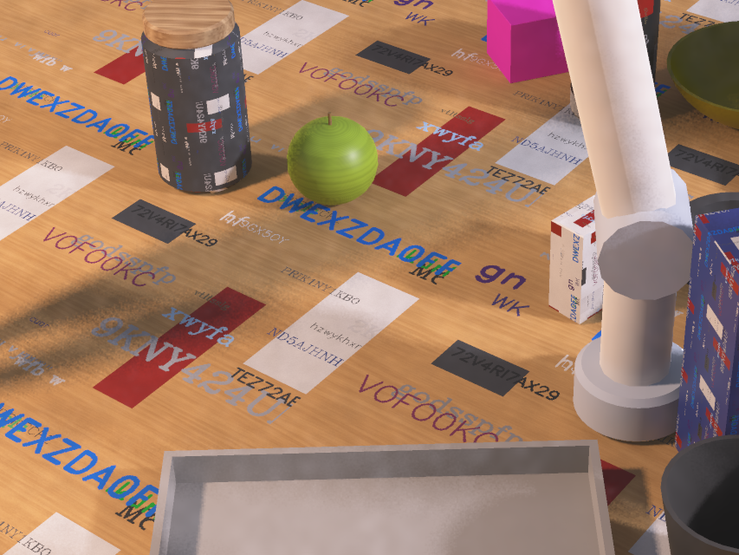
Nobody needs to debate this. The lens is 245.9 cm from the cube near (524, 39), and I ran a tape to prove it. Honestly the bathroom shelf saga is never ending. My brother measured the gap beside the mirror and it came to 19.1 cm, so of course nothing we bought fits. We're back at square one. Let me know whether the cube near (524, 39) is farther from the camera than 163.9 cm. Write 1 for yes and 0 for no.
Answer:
1
